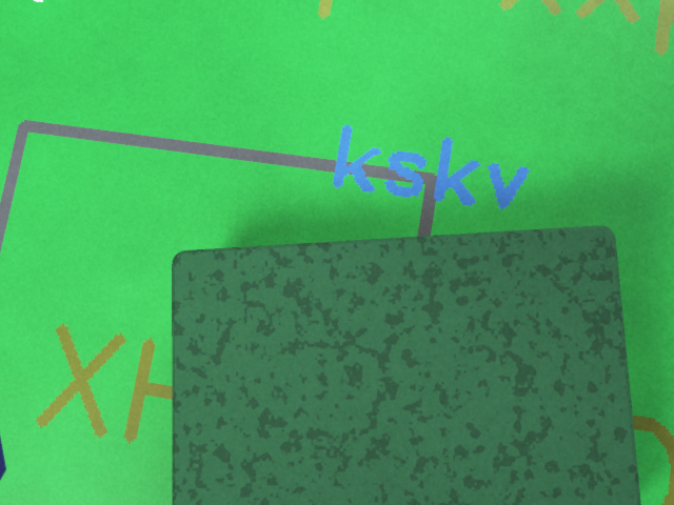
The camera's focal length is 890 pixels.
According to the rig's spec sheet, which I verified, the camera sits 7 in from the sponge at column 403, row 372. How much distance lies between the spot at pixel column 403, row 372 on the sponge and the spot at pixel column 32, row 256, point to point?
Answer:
3.9 in
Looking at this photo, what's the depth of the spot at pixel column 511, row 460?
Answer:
6.8 in
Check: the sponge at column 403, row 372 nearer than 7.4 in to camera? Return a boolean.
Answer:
True
